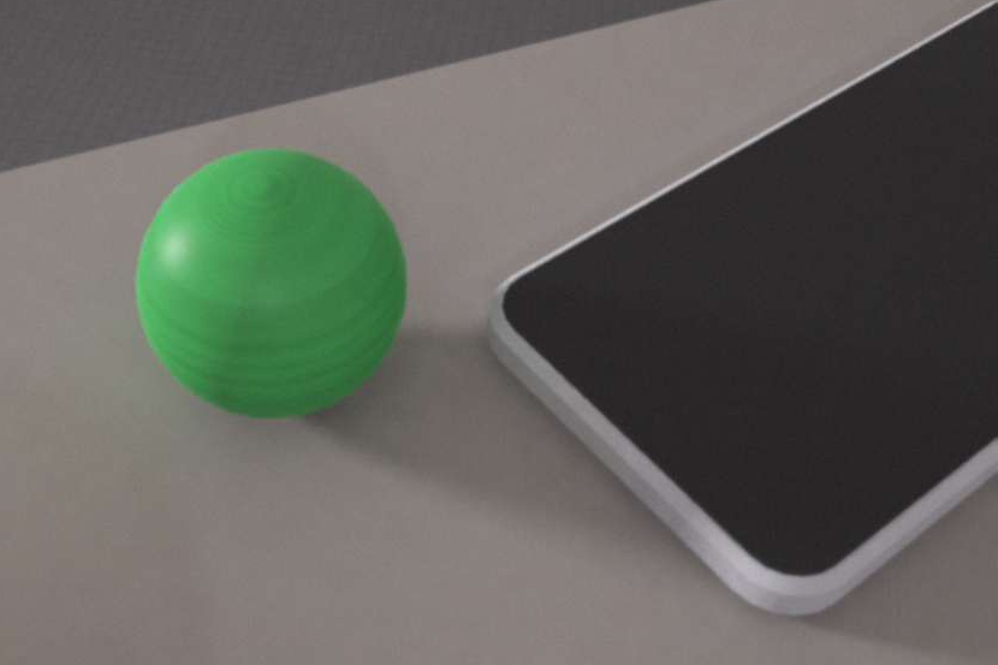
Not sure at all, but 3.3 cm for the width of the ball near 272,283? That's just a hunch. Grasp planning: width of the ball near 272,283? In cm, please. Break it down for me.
Distance ≈ 19.1 cm
Opposite edges: (136, 283), (405, 283)
Apparent size = 405 - 136 = 269 px
Focal length ≈ 1340 px
Actual size = distance × apparent size / focal length = 19.1 × 269 / 1340 = 3.8 cm
